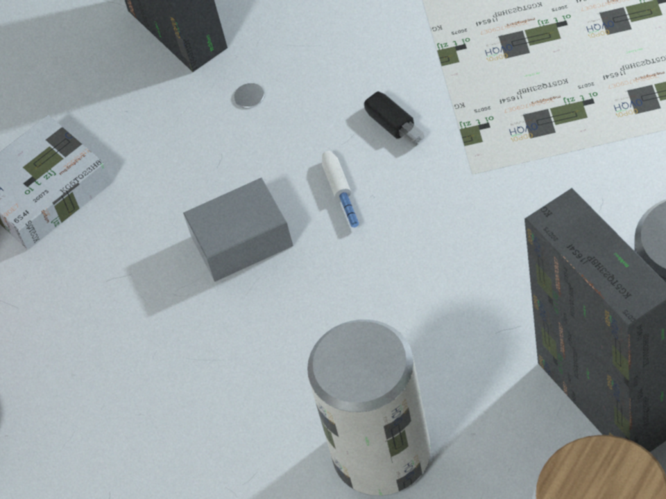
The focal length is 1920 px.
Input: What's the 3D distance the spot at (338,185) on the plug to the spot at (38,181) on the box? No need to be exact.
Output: About 0.2 m.
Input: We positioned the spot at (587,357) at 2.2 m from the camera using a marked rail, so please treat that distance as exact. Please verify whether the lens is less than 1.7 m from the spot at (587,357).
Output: Nope.
